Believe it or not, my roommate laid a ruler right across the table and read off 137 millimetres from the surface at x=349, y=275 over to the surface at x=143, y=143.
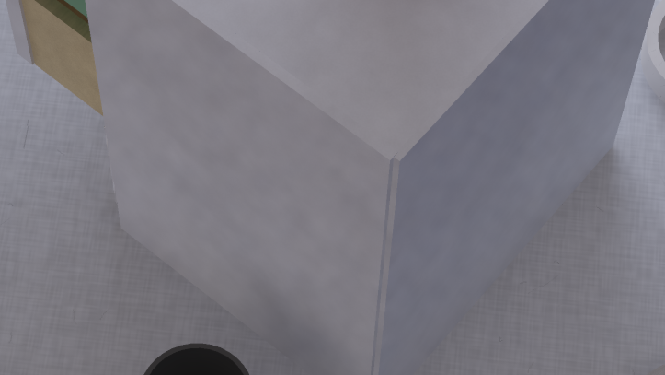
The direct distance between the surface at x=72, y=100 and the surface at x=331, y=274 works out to 274 millimetres.
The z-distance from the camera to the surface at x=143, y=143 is 1076 millimetres.
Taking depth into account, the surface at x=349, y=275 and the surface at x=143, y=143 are 137 millimetres apart.
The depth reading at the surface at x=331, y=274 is 1029 millimetres.
